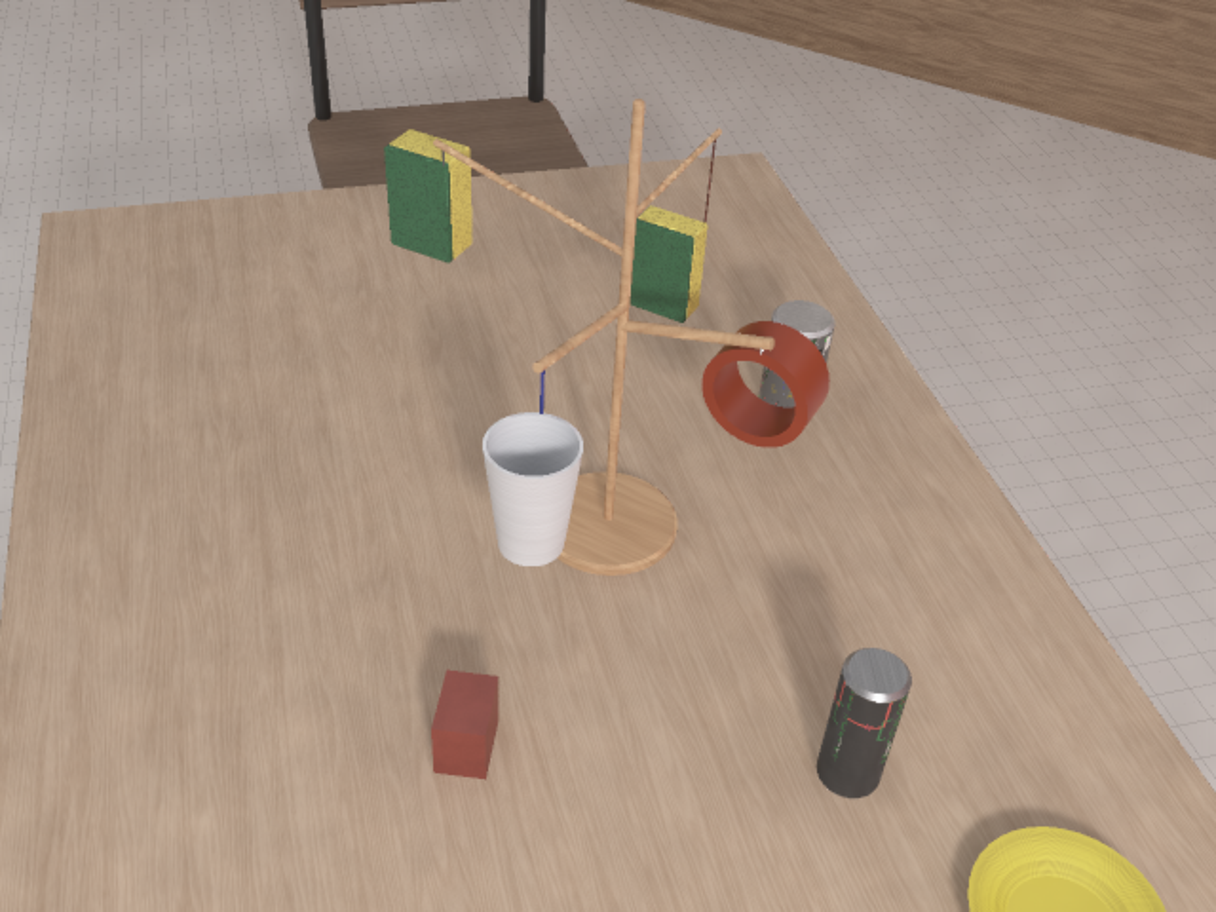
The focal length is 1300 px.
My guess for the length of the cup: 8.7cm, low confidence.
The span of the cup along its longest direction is 12.2cm.
